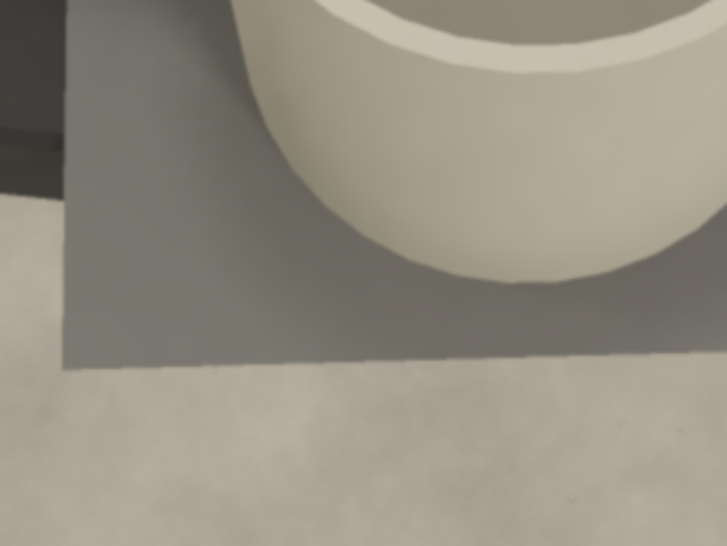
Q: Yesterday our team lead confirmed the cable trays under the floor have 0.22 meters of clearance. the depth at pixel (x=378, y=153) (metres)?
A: 0.35
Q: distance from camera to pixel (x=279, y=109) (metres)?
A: 0.37
